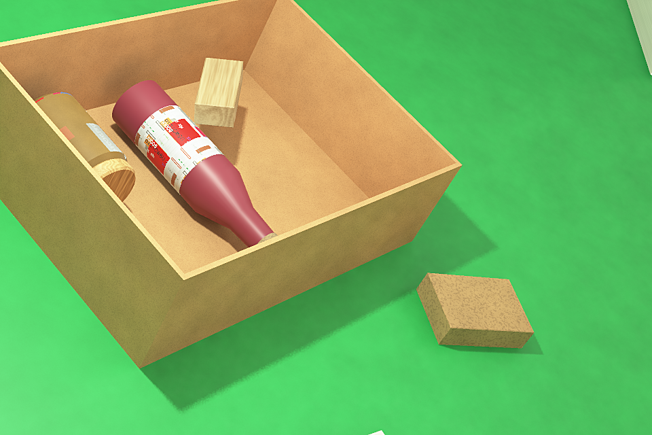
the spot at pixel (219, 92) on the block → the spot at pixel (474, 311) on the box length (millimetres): 349
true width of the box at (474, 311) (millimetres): 112
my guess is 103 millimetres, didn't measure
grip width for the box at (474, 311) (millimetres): 112
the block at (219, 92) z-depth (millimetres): 1243
